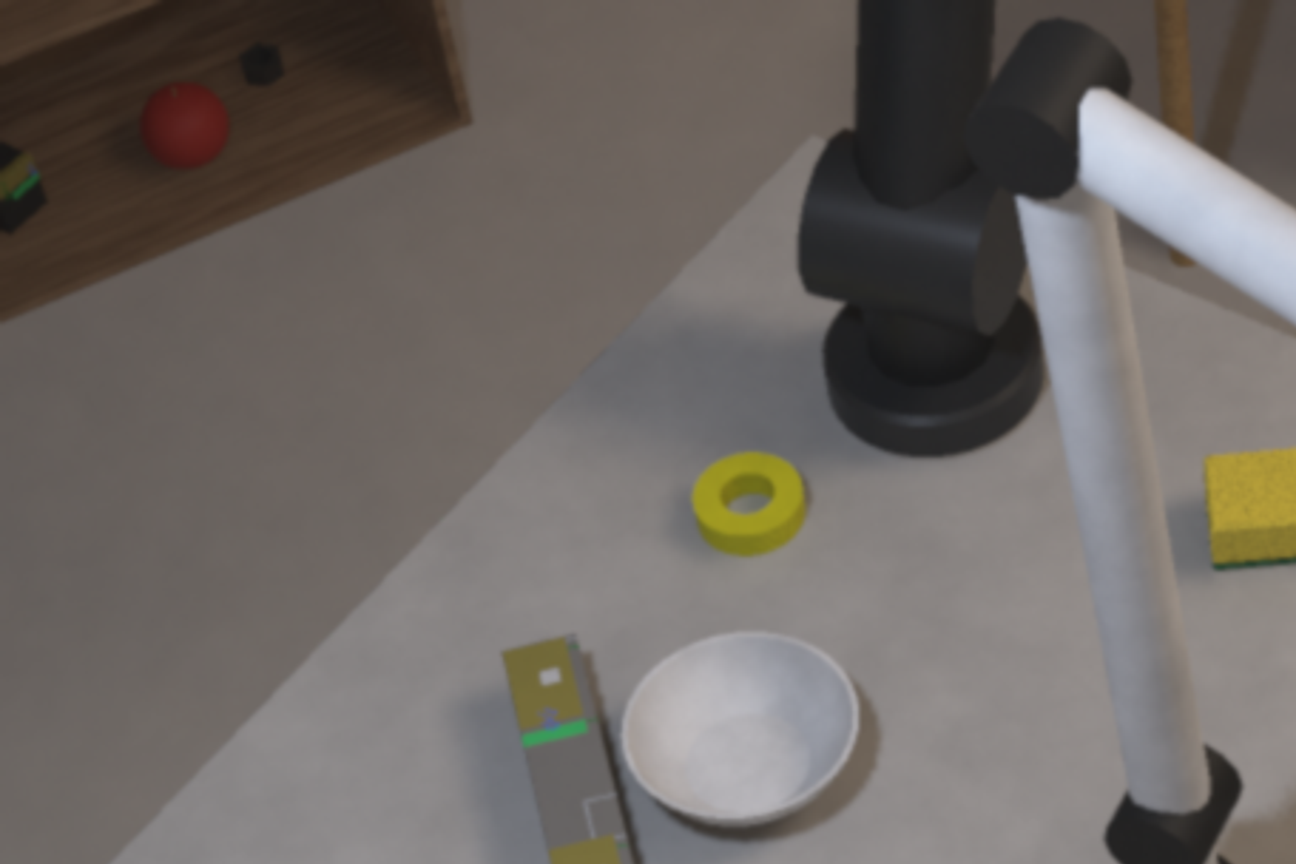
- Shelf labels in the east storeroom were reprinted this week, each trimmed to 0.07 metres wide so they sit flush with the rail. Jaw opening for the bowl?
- 0.12 metres or so.
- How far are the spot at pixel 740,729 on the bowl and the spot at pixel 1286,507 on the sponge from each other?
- Around 0.33 metres, point to point.
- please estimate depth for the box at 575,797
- Estimated at 2.25 metres.
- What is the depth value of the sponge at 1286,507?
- Estimated at 2.34 metres.
